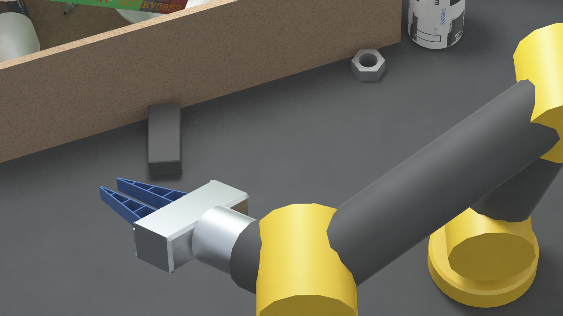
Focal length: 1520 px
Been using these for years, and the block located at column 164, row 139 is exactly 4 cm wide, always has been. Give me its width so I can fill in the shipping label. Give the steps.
Real span = 4.0 cm (as stated)
There's nothing to calculate: the width is 4.0 cm.
